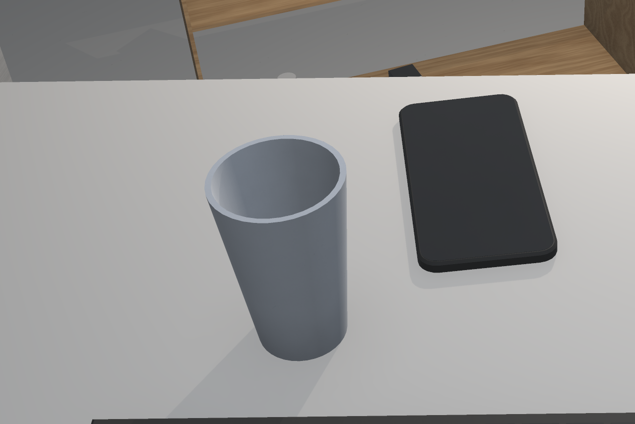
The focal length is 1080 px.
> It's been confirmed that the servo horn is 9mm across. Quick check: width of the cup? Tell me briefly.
57mm, roughly.
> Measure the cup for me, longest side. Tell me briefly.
I make the cup about 111mm.
